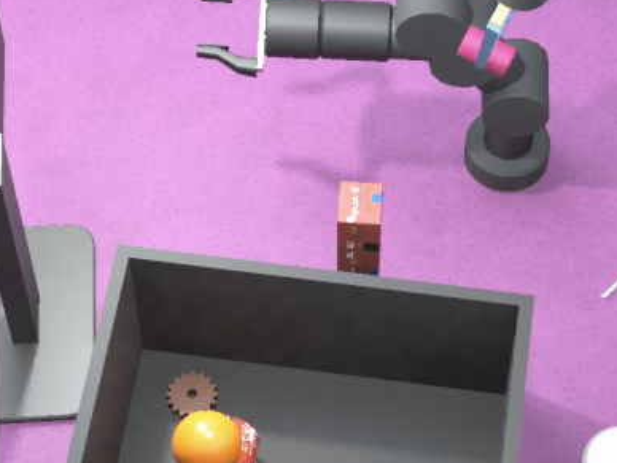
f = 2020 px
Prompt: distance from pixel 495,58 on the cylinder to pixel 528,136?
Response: Approx. 0.9 feet.

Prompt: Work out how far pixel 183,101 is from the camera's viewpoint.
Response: Approx. 7 feet.

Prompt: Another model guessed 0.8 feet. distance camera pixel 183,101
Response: Approx. 7 feet.

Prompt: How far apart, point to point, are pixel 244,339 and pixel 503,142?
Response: Approx. 1.1 feet.

